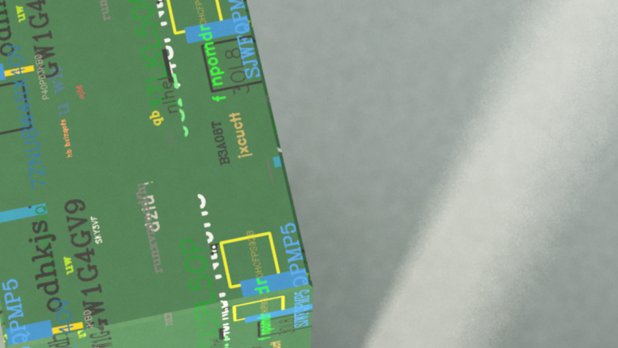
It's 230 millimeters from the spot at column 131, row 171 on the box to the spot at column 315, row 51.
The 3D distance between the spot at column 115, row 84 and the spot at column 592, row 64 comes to 262 millimeters.
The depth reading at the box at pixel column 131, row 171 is 625 millimeters.
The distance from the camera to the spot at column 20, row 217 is 620 millimeters.
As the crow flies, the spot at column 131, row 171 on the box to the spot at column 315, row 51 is 230 millimeters.
